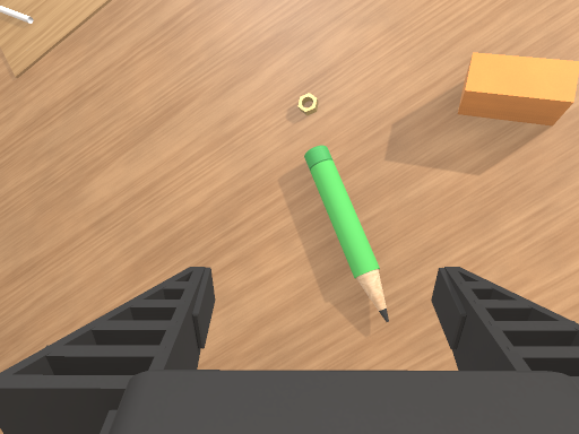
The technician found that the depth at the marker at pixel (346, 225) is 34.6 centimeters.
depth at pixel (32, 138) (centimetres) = 47.8
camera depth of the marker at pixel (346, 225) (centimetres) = 34.6
